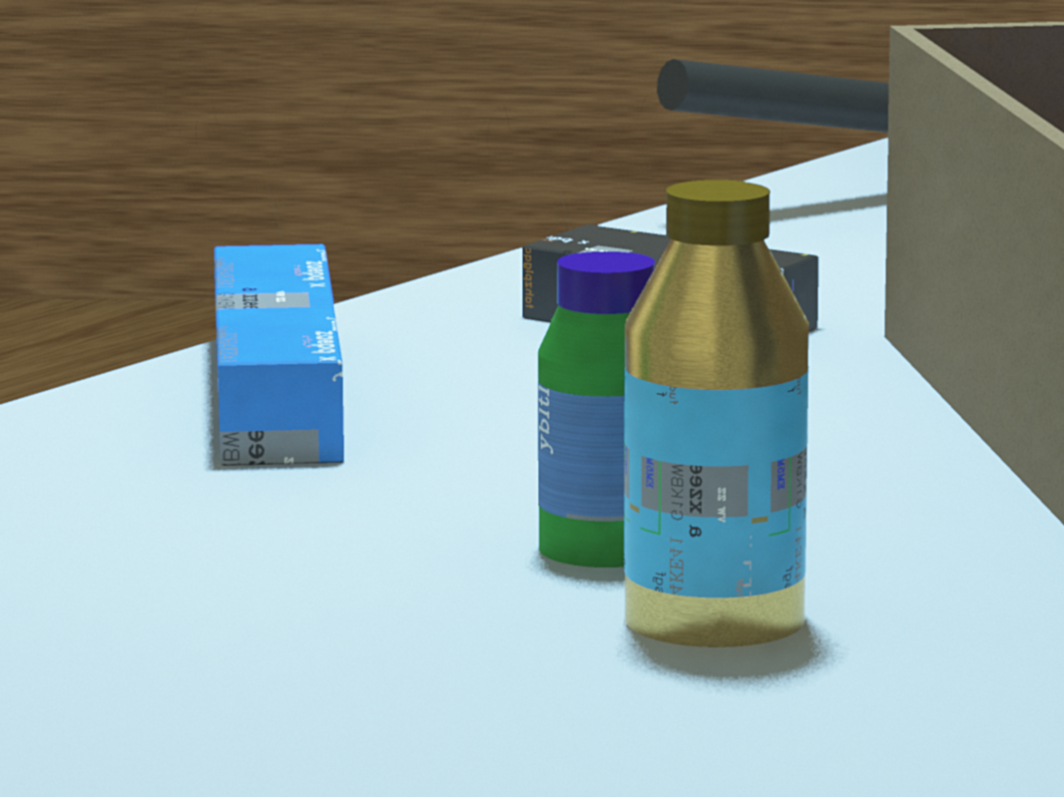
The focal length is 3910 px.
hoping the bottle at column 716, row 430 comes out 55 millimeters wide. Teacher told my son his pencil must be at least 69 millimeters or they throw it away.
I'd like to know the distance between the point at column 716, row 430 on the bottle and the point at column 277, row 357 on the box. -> 247 millimeters
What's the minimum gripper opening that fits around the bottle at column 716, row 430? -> 53 millimeters
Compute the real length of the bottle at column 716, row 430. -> 135 millimeters
